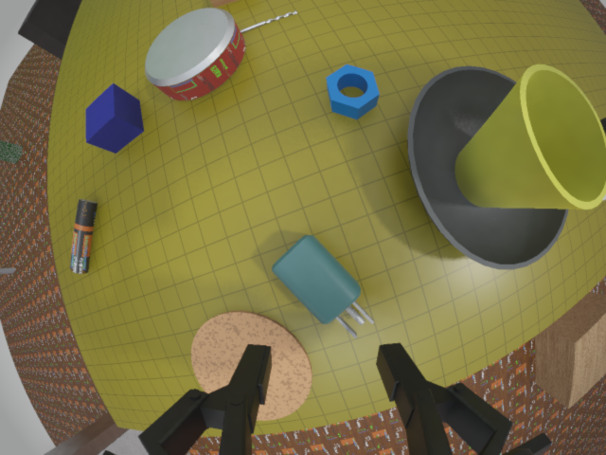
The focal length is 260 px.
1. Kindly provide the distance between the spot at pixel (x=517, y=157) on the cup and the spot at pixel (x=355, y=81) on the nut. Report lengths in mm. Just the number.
121
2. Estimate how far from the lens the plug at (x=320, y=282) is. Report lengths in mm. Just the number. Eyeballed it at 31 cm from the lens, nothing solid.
132
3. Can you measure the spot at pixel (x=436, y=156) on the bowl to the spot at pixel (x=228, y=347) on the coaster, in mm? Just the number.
196
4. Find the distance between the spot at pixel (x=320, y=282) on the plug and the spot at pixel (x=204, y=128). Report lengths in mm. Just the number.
145
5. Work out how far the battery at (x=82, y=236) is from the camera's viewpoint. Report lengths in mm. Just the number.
179
